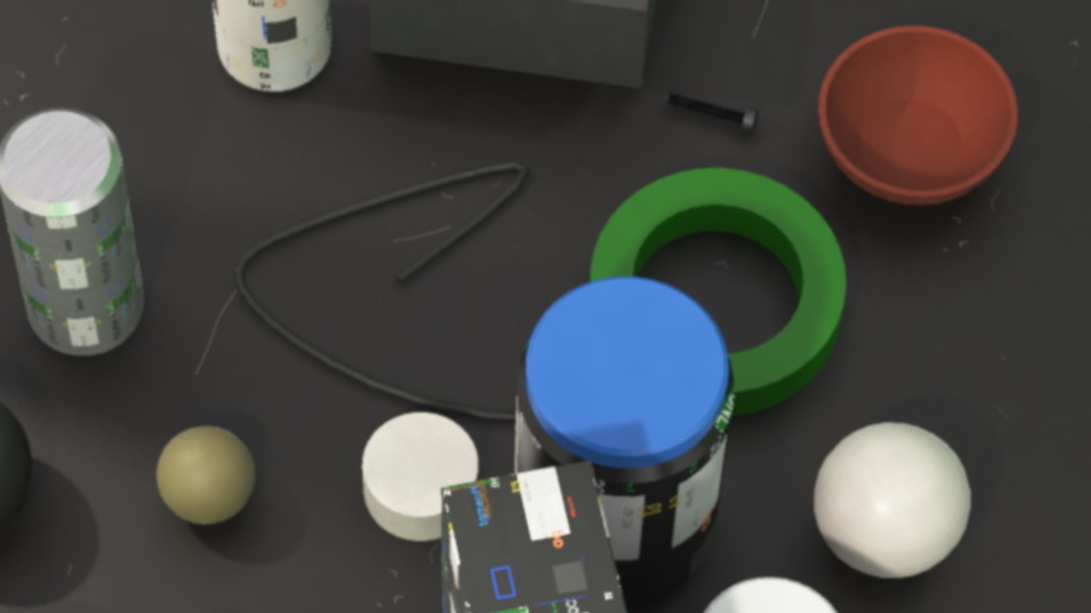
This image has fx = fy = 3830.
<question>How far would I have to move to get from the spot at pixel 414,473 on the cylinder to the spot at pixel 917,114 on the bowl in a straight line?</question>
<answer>Approximately 0.3 m.</answer>
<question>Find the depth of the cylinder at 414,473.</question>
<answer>Approximately 1.7 m.</answer>
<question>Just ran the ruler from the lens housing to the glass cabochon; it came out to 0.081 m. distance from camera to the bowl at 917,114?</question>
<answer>Approximately 1.8 m.</answer>
